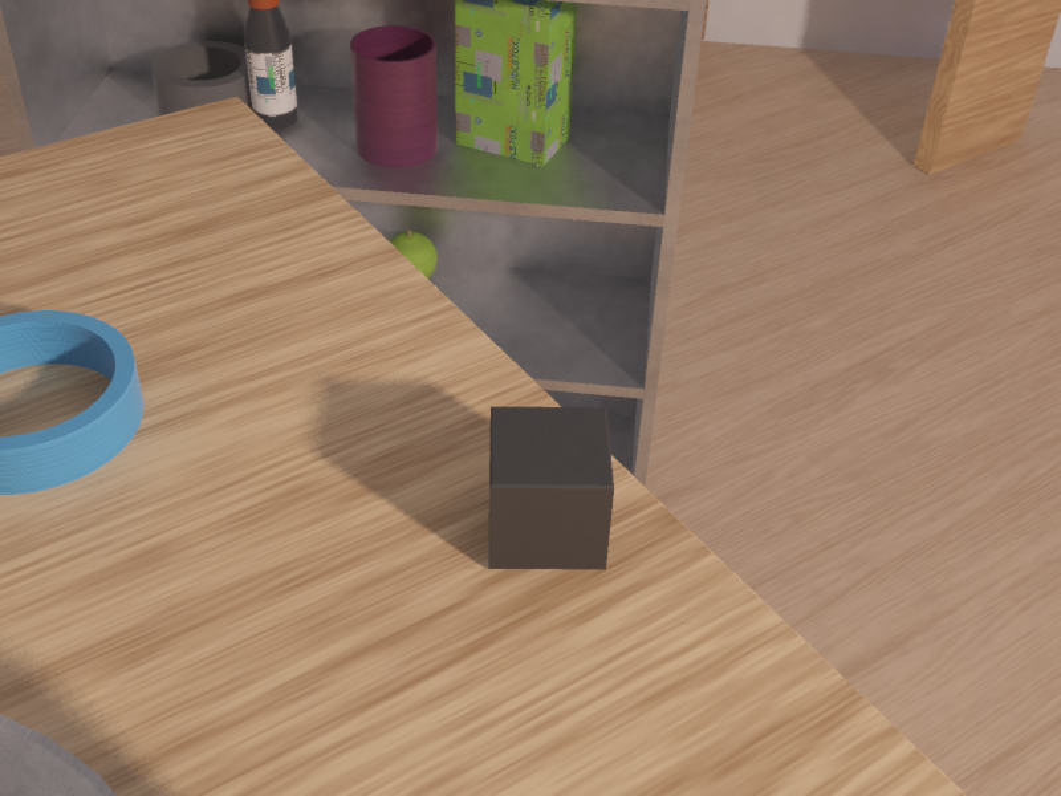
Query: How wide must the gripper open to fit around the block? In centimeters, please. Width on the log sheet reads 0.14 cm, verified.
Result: I think there's been a mix-up: it looks like 4.5 cm, not 0.14 cm.
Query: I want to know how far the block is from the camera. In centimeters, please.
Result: Depth: 46.4 cm.
